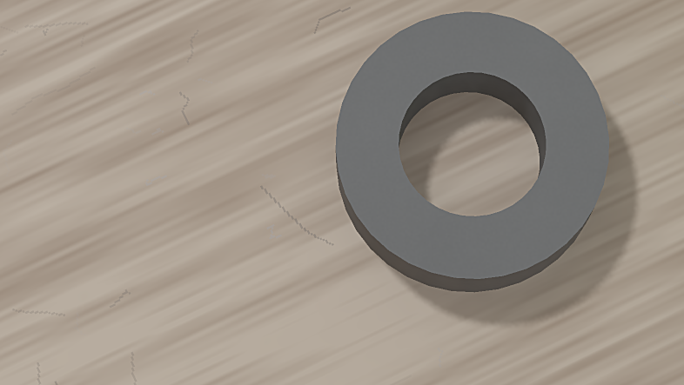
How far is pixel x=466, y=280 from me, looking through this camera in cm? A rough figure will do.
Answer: 52 centimeters
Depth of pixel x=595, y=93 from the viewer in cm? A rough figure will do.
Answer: 52 centimeters
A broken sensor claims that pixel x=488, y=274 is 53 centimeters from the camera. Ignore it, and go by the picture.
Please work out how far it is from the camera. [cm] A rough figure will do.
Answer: 52 centimeters
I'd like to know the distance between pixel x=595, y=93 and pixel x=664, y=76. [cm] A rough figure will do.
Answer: 3 centimeters
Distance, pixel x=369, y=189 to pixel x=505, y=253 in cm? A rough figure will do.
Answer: 3 centimeters
